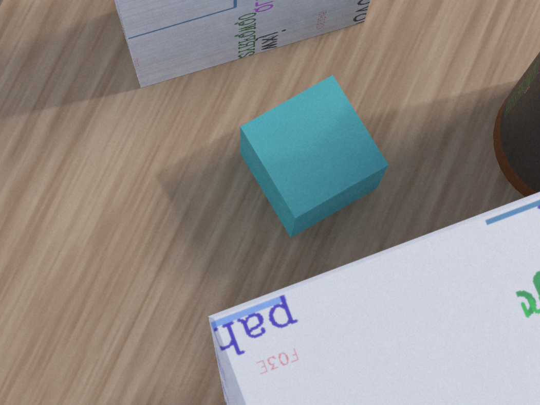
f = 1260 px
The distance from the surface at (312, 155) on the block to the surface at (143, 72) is 8.3cm.
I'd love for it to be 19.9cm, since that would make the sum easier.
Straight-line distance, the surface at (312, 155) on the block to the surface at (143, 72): 8.3cm.
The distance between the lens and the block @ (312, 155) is 49.6cm.
